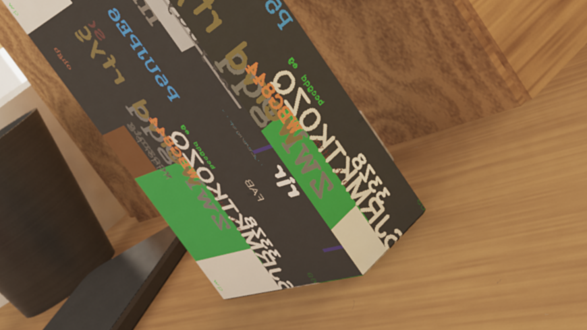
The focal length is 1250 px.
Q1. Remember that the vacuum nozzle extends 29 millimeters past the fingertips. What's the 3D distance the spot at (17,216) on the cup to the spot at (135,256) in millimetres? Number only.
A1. 78

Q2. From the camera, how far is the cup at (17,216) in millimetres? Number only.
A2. 627

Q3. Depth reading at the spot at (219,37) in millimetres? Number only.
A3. 375

